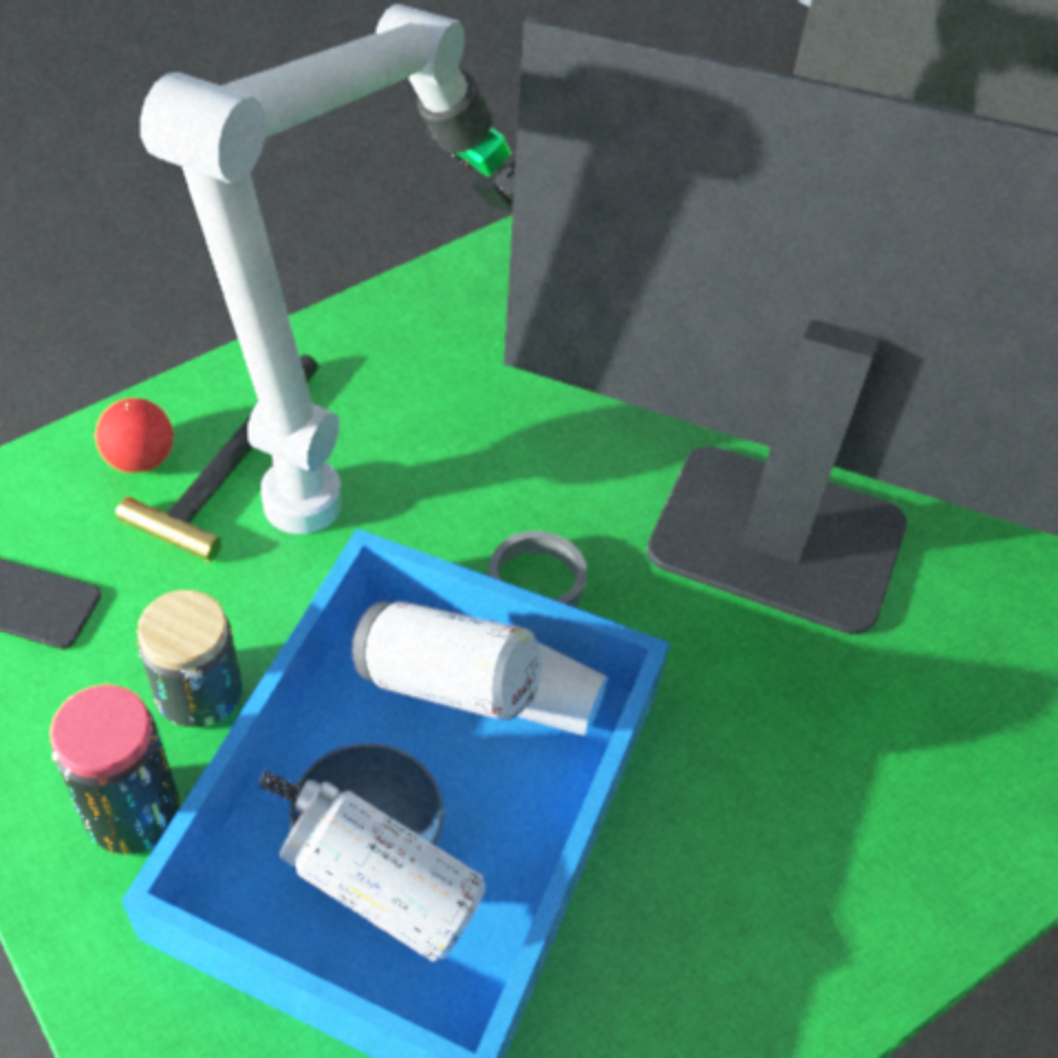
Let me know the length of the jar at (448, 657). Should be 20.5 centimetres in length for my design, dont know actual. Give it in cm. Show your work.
Distance from the camera: about 108.0 cm
Edge pixels: (355, 634), (539, 680)
Apparent span = sqrt((539 - 355)^2 + (680 - 634)^2) = 190 px
Focal length: about 1310 px
Physical span = distance from the camera * apparent span / focal length = 108.0 * 190 / 1310 = 15.7 cm
